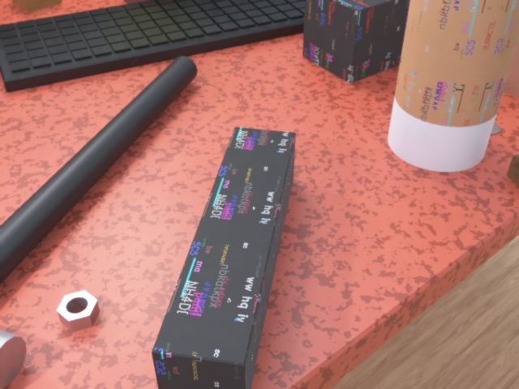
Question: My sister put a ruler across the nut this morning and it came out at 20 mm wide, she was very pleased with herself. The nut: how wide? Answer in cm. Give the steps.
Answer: Actual size ≈ 2.0 cm (your figure)
Answer: 2.0 cm
